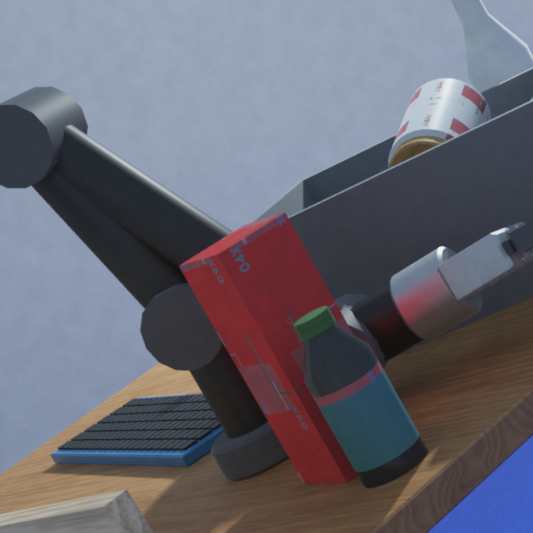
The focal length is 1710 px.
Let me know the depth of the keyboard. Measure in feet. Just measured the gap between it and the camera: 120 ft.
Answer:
That 120 ft doesn't fit this picture. I'd estimate 6.1 ft.
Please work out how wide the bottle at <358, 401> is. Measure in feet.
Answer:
Approximately 0.2 ft.
